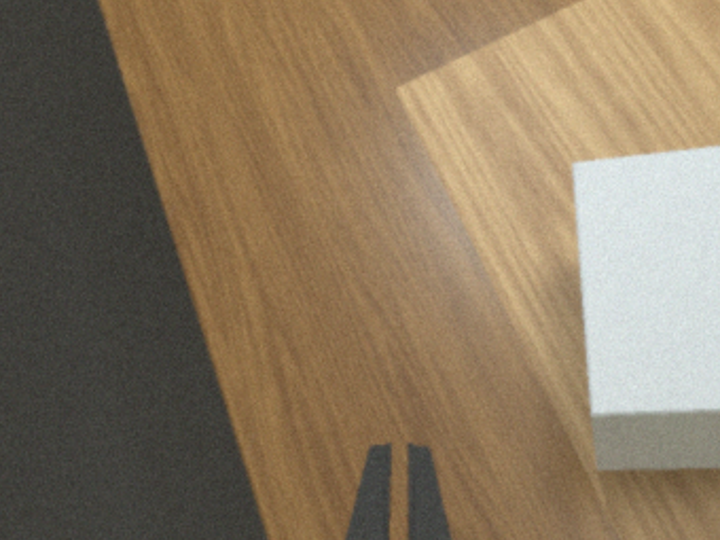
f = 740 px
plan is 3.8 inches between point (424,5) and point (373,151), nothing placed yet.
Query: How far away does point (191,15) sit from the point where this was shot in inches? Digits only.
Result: 19.4
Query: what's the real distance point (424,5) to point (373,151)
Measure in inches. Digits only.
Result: 4.1
